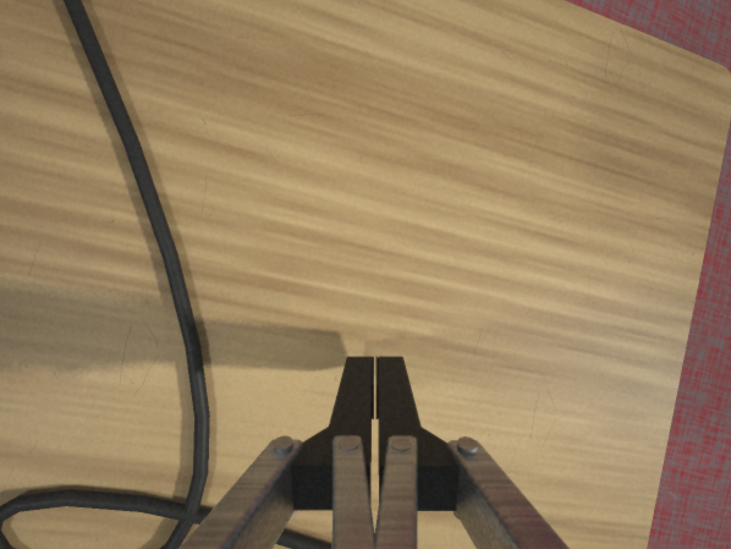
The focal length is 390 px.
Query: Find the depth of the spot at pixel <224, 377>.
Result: About 14.2 centimetres
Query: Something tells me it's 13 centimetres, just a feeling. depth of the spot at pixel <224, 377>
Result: About 14.2 centimetres
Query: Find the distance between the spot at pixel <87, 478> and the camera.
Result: About 13.5 centimetres
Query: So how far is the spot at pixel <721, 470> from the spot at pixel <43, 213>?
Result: About 30.7 centimetres
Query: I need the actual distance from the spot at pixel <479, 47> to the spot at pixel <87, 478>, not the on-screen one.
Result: About 21.5 centimetres
